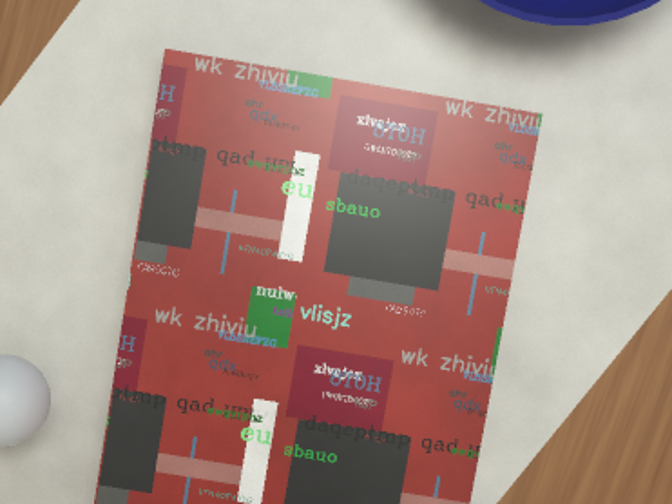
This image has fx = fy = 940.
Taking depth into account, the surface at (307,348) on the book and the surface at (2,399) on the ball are 13.1 centimetres apart.
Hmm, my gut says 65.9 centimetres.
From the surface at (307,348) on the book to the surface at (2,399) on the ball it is 13.1 centimetres.
